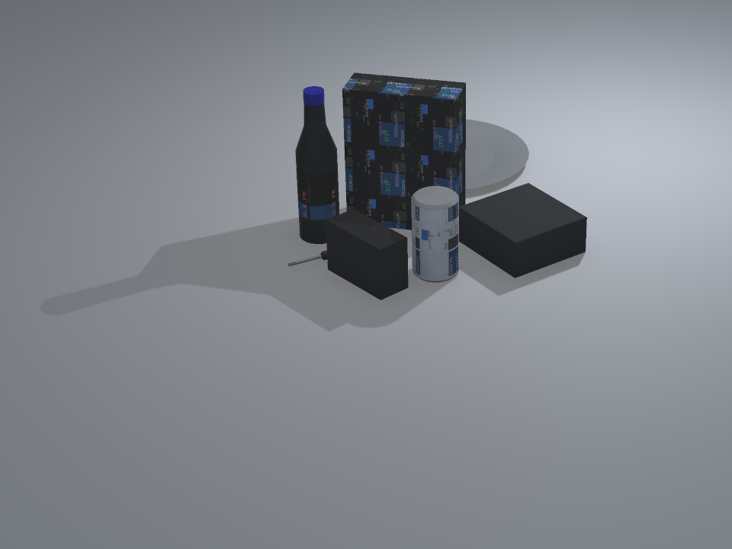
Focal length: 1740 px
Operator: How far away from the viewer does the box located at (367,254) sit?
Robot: Approx. 2.39 m.
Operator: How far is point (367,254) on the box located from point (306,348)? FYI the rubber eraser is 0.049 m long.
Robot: Approx. 0.17 m.
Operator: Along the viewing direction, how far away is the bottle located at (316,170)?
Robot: Approx. 2.49 m.
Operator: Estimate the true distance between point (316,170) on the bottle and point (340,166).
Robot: Approx. 0.28 m.
